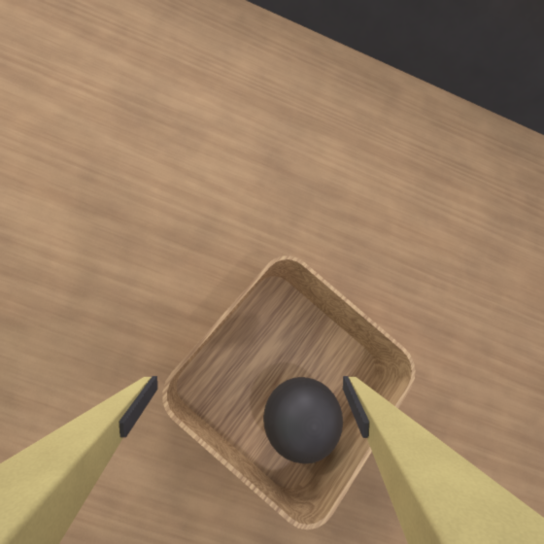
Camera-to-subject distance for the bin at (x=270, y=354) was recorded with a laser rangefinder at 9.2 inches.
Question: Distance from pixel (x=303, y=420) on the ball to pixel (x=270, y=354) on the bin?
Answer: Roughly 2.4 inches

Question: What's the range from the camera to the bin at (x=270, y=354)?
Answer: 9.2 inches

